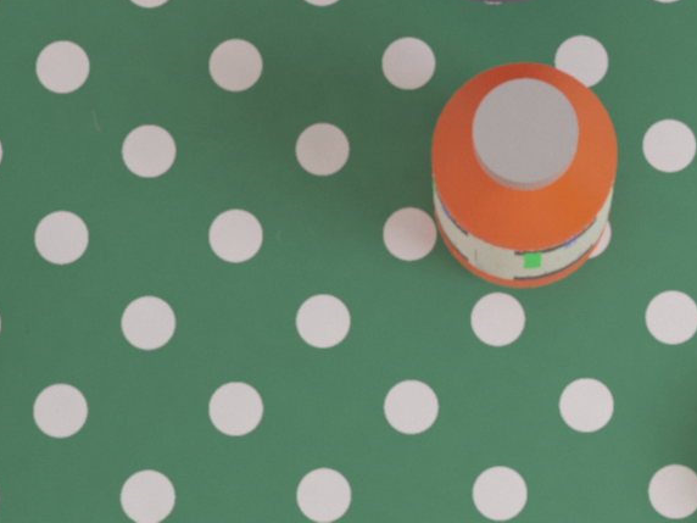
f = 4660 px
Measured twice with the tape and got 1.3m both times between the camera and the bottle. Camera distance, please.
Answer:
1.3m
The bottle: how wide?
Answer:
0.05m
